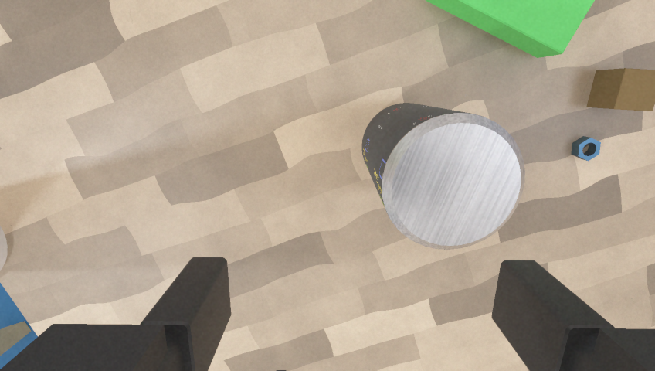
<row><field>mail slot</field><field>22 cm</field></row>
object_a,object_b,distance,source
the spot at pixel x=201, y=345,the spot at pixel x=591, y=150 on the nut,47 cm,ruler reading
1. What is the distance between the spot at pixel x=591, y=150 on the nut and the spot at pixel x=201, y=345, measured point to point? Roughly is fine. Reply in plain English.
Straight line: 47 cm.
